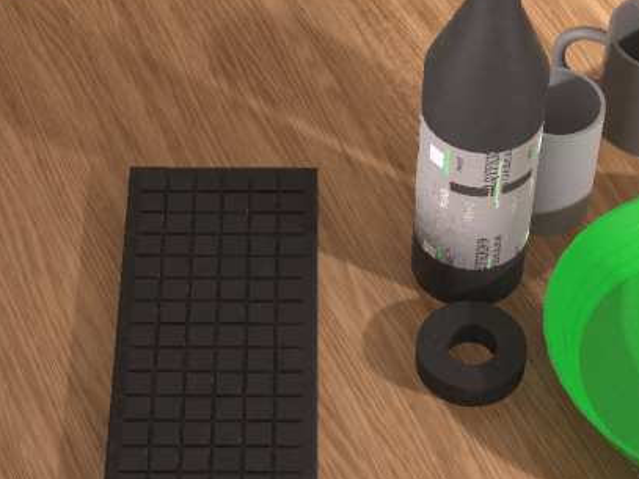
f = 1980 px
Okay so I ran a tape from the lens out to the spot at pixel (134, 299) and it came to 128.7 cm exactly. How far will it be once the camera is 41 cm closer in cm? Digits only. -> 87.7
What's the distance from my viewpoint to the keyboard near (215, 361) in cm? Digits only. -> 125.8
